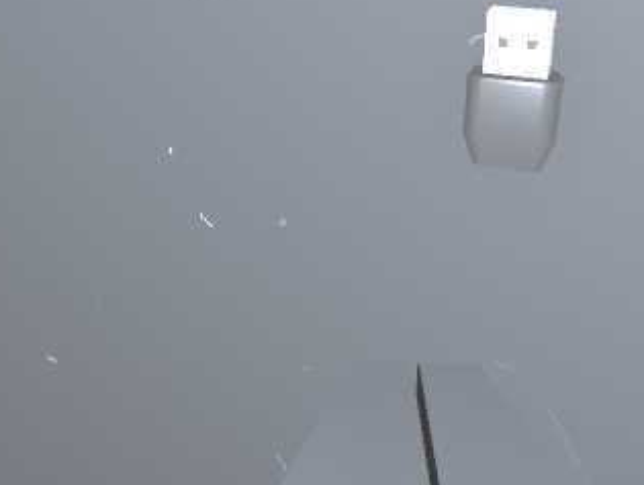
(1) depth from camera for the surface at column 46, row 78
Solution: About 23.8 cm.
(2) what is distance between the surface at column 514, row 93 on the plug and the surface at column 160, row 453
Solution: 13.7 cm
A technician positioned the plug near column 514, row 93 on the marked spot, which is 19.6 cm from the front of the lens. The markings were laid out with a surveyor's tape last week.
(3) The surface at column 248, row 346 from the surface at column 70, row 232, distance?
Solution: I get 5.1 cm.
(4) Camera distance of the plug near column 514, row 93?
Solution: Using the given value, 19.6 cm.
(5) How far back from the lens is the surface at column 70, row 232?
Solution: It's 25.4 cm away.
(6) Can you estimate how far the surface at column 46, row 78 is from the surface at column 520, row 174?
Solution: I get 10.8 cm.
